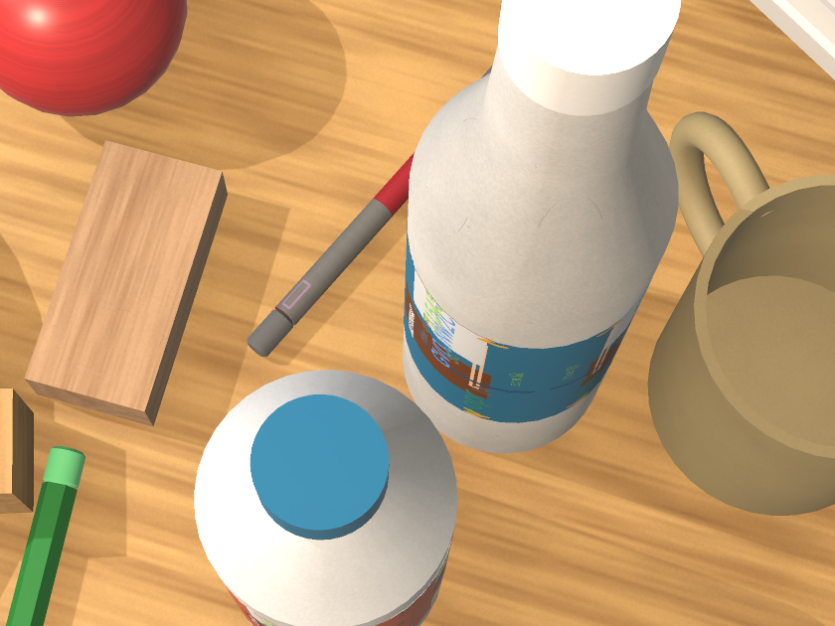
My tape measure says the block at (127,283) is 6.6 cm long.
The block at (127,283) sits 42.4 cm from the camera.
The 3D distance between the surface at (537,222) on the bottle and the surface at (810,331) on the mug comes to 16.2 cm.
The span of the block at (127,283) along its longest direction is 6.6 cm.
